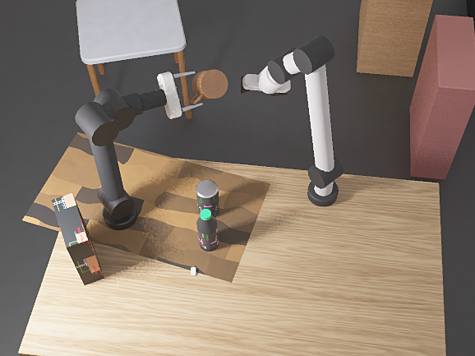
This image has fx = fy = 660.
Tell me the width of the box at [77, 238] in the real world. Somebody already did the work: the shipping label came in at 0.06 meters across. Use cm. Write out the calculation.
Depth ~ 174.3 cm
Endpoints: (65, 243), (89, 235)
Apparent size = sqrt((89 - 65)**2 + (243 - 235)**2) = 25 px
Actual size = depth * apparent size / focal length = 174.3 * 25 / 660 = 6.6 cm
